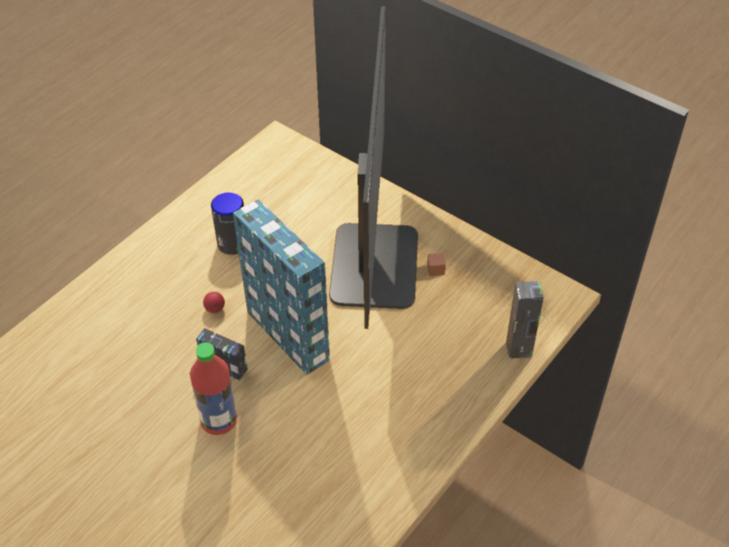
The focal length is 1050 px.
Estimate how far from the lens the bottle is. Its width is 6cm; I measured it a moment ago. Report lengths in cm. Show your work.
Physical span: about 6.0 cm, as given
Endpoints: (193, 392), (231, 385)
Span in the image = sqrt((231 - 193)^2 + (392 - 385)^2) = 39 px
Distance = focal length * physical span / span in the image = 1050 * 6.0 / 39 = 161.5 cm
